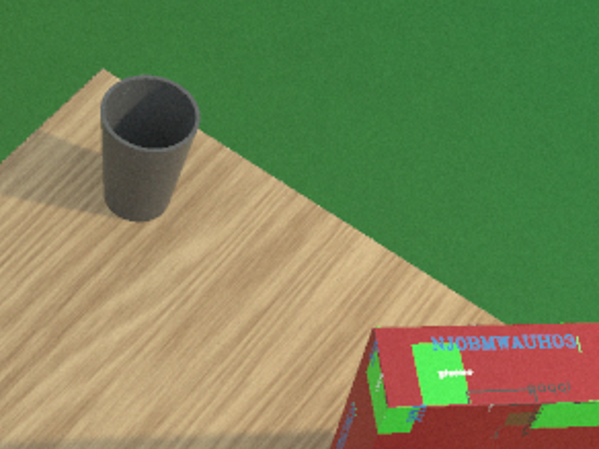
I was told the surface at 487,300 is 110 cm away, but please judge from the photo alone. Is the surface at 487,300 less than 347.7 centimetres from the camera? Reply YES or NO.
YES
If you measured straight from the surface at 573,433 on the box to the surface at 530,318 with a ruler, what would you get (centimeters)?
Somewhere around 100.6 centimetres.
